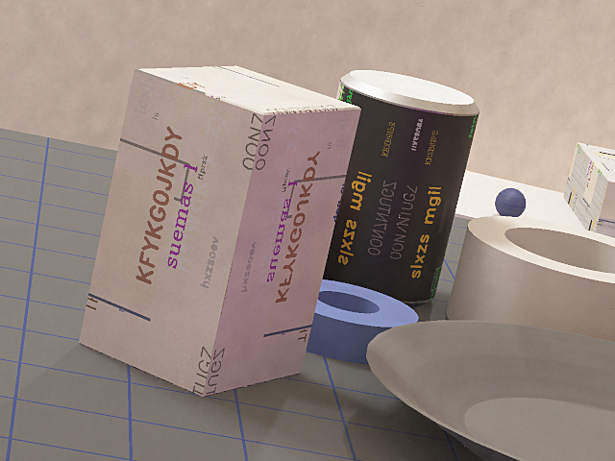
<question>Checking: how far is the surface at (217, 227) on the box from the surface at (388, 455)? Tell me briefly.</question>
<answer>Around 11.9 cm.</answer>
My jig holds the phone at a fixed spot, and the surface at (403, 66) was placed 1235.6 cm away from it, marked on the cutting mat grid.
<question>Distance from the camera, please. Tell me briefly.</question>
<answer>1235.6 cm, going by the figure you gave.</answer>
